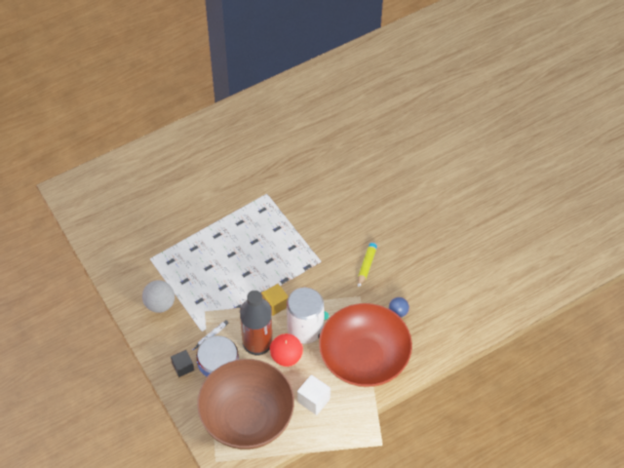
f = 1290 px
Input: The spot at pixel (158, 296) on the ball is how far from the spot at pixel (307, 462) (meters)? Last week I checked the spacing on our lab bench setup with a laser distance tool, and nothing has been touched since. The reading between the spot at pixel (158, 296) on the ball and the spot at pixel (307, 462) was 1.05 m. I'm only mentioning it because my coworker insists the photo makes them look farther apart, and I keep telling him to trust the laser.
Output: 1.05 m
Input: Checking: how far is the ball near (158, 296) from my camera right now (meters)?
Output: Approximately 2.65 m
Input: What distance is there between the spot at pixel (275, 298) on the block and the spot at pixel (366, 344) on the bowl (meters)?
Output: Approximately 0.21 m
